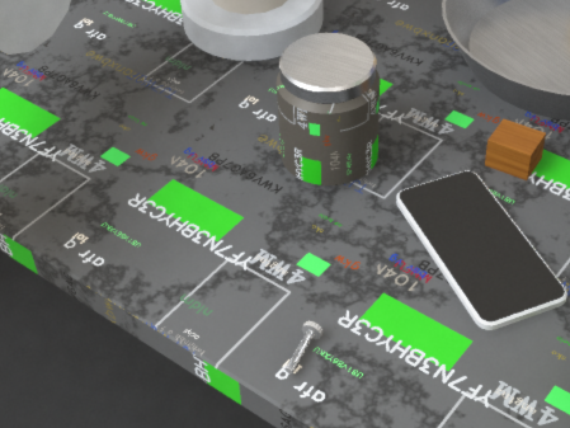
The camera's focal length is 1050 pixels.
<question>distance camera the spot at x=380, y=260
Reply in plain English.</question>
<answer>It's 77 centimeters away.</answer>
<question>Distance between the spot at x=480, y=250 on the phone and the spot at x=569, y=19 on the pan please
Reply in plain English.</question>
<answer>It's about 31.9 centimeters.</answer>
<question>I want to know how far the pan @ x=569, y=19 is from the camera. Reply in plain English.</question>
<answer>The camera is 96.9 centimeters from the pan @ x=569, y=19.</answer>
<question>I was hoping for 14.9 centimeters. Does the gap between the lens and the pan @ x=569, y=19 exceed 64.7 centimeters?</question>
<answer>yes</answer>
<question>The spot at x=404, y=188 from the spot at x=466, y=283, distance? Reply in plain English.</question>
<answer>~11.4 centimeters</answer>
